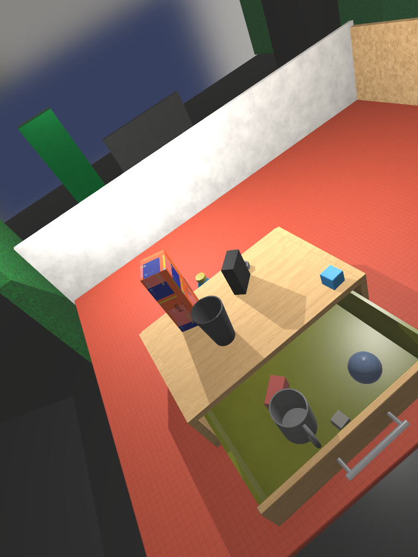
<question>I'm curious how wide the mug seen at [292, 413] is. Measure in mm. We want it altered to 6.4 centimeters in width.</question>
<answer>The mug seen at [292, 413] measures 72 mm across.</answer>
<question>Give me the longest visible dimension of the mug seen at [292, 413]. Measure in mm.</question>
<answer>The longest visible dimension of the mug seen at [292, 413] is 116 mm.</answer>
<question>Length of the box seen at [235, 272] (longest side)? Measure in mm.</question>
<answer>The span of the box seen at [235, 272] along its longest direction is 108 mm.</answer>
